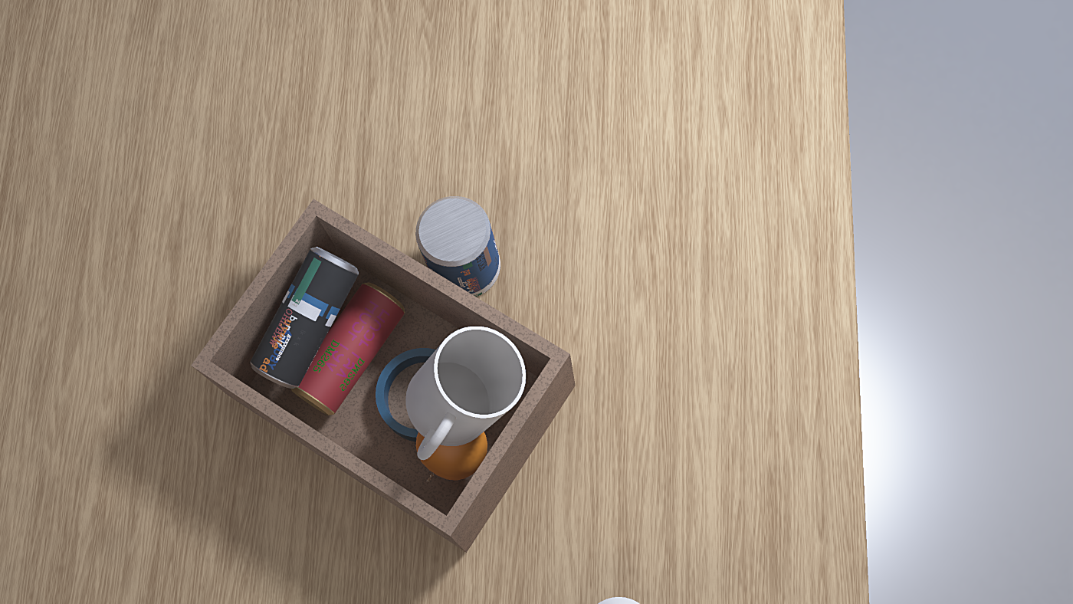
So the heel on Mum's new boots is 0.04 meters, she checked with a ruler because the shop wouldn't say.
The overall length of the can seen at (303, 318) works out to 0.14 meters.
